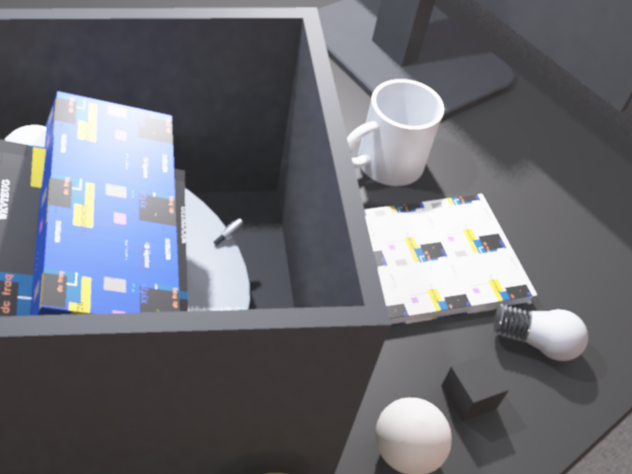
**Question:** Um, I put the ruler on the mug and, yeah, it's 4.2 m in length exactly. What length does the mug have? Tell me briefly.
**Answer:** It looks closer to 4.2 inches, so I'd double-check that 4.2 m.

